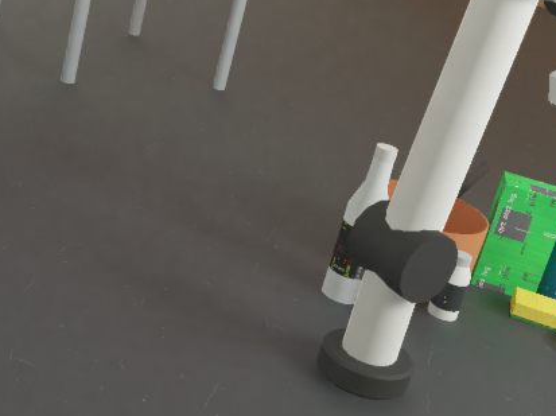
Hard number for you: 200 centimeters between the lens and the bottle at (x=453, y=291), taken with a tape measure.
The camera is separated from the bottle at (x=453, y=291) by 200 centimeters.
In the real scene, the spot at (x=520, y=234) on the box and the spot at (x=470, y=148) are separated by 63.7 centimeters, point to point.
